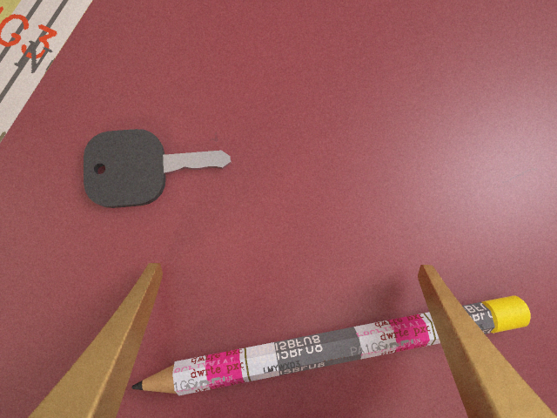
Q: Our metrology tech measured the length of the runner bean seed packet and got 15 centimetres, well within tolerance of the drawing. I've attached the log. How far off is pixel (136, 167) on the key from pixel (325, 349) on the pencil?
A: 8.9 centimetres.
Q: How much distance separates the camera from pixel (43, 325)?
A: 12.8 centimetres.
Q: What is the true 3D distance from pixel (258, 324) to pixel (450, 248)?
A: 7.3 centimetres.
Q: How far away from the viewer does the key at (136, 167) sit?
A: 13.5 centimetres.
